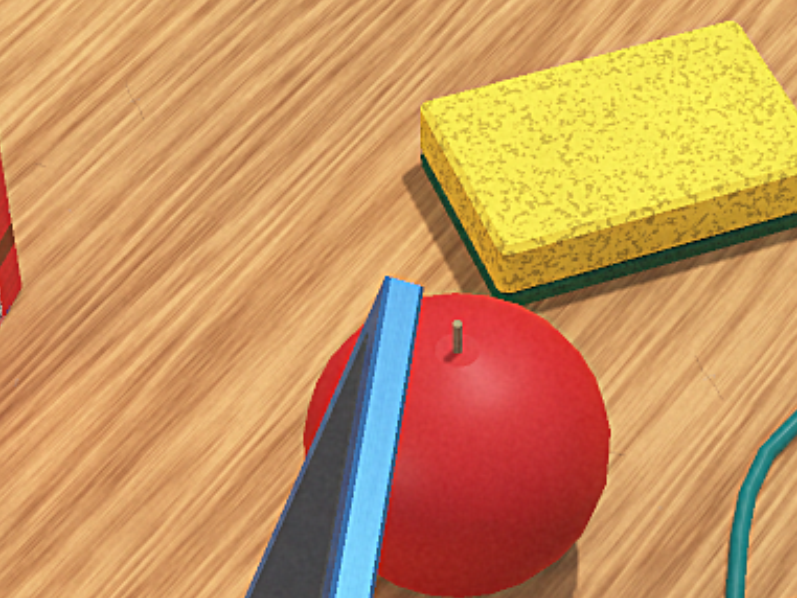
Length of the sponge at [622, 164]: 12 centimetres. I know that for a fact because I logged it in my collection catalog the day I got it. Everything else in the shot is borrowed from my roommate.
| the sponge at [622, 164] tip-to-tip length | 12 centimetres. |
